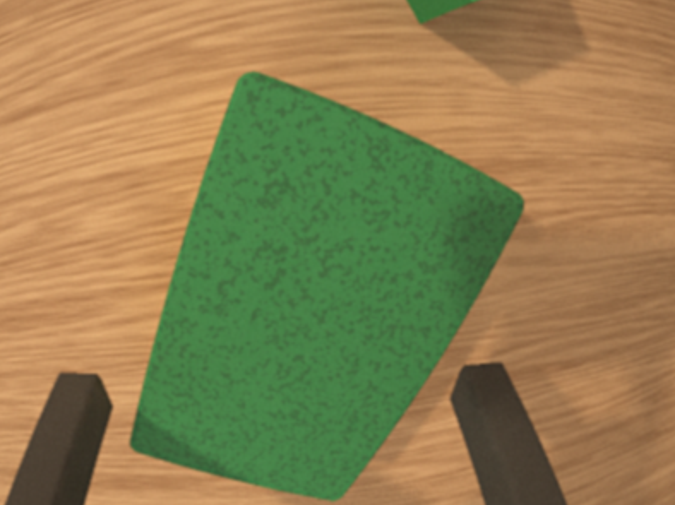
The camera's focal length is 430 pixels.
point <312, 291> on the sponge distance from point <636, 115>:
11 centimetres
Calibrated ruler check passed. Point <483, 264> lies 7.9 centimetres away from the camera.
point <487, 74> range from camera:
9.4 centimetres
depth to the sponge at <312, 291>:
7.6 centimetres
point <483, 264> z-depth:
7.9 centimetres
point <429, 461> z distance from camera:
13.7 centimetres
